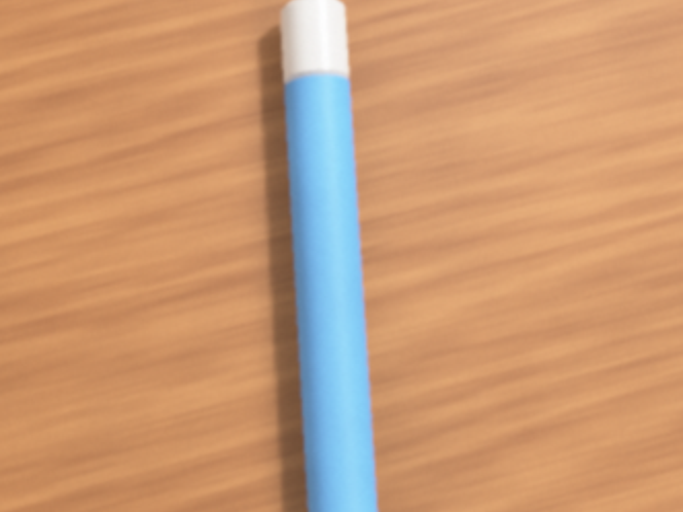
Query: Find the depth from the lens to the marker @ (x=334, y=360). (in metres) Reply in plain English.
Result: Its depth is about 0.164 m.
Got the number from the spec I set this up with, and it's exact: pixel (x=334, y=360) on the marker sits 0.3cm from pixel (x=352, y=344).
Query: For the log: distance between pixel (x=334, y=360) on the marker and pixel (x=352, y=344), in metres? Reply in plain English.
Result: The answer is 0.003 m.
